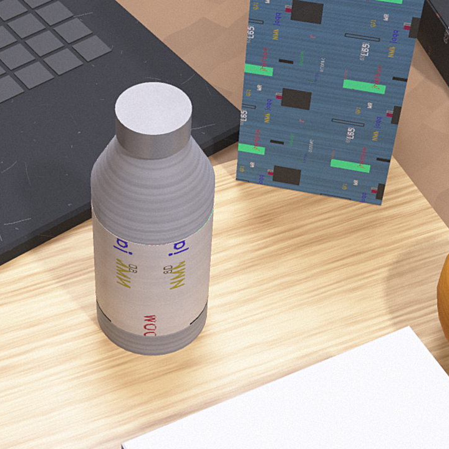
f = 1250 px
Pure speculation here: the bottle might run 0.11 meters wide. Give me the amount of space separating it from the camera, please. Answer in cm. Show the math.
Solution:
Physical span ~ 5.0 cm
Edges: (92, 219), (212, 219)
Apparent span = 212 - 92 = 120 px
Distance = focal length * physical span / apparent span = 1250 * 5.0 / 120 = 52.1 cm
